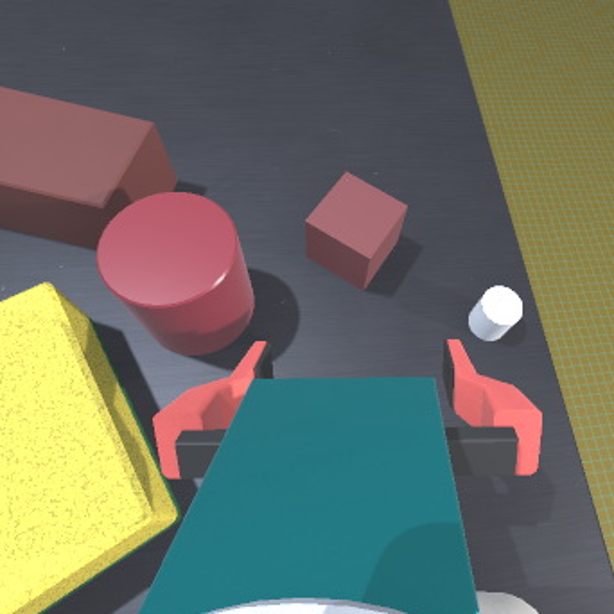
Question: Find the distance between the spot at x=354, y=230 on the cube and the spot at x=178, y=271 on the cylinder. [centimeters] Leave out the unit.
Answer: 7.3

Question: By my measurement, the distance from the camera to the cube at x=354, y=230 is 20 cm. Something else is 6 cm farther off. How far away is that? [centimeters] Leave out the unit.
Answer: 26

